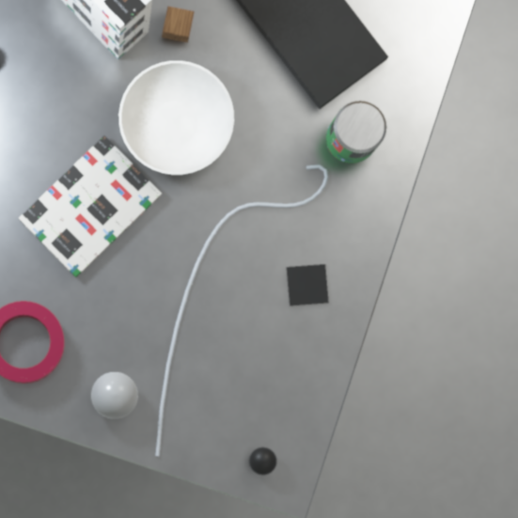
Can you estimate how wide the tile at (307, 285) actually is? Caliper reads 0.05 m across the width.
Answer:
0.05 m
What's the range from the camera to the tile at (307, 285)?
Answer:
2.85 m
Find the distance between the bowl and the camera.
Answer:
2.87 m
